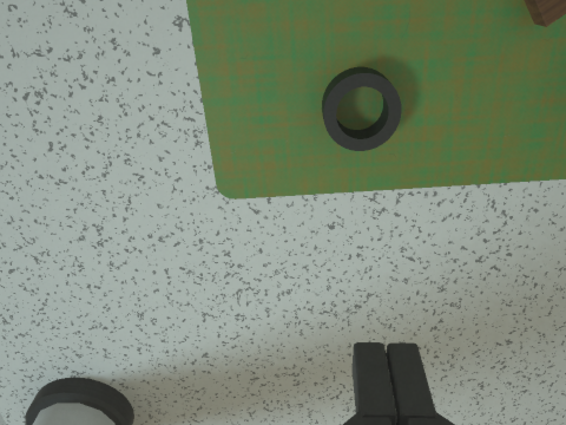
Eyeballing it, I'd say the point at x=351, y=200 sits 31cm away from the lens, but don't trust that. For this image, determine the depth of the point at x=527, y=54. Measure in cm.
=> 28.7cm or so.
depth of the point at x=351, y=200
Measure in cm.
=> About 33.4cm.
